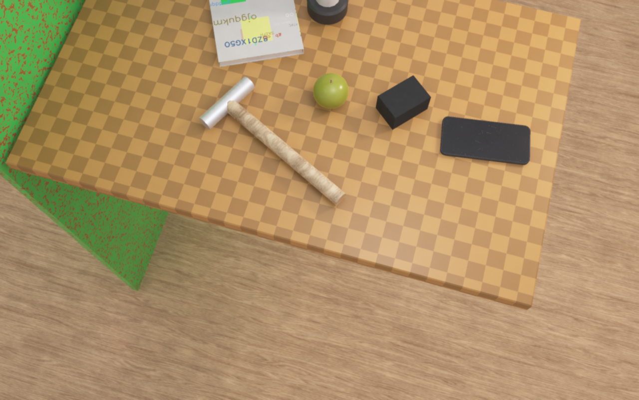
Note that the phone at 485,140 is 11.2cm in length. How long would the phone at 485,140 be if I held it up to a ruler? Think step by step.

Actual size ~ 11.2 cm (as stated)
So the length is 11.2 cm.
